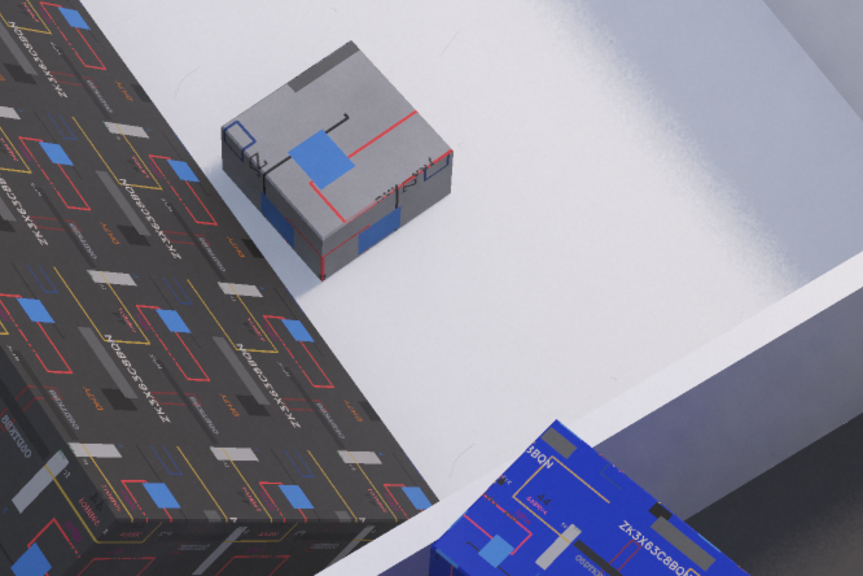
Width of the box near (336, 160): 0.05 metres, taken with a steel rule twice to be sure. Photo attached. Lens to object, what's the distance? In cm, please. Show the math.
Real size = 5.0 cm (your figure)
Opposite edges: (261, 211), (412, 106)
Size in the image = √((412 - 261)² + (211 - 106)²) = 184 px
Focal length ≈ 3840 px
Distance = focal length × real size / size in the image = 3840 × 5.0 / 184 = 104.3 cm
